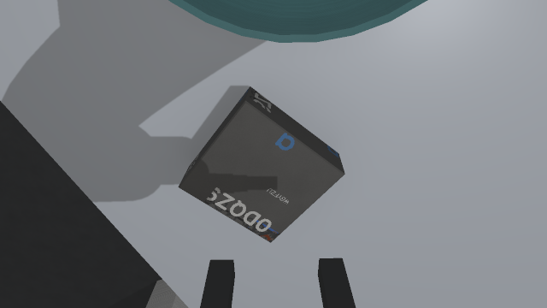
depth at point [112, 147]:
21.4 cm
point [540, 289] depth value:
26.8 cm
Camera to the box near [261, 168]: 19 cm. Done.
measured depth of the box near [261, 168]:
19 cm
